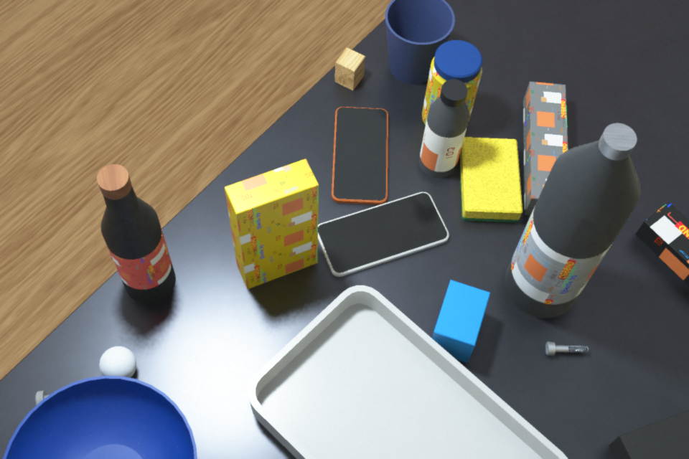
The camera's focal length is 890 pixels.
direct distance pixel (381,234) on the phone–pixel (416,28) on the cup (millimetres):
306
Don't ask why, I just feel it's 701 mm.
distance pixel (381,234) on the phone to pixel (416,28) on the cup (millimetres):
306
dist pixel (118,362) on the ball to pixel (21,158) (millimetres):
1262
